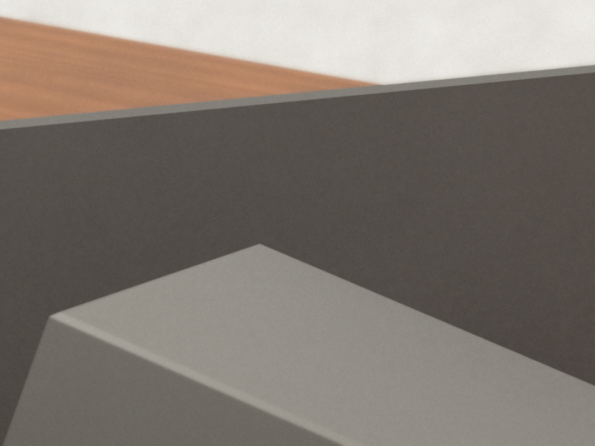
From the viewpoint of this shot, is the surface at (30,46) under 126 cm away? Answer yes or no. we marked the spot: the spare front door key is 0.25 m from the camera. Yes.
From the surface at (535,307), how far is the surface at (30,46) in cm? 50.8
